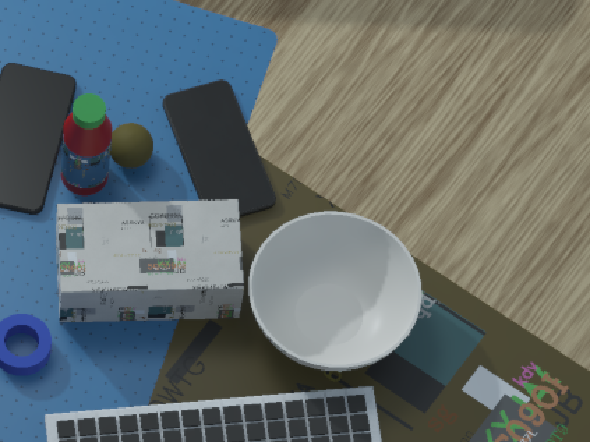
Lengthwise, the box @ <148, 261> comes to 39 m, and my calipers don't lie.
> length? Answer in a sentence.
It looks closer to 0.17 m, so I'd double-check that 39 m.
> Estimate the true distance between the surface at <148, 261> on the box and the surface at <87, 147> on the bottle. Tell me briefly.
0.12 m
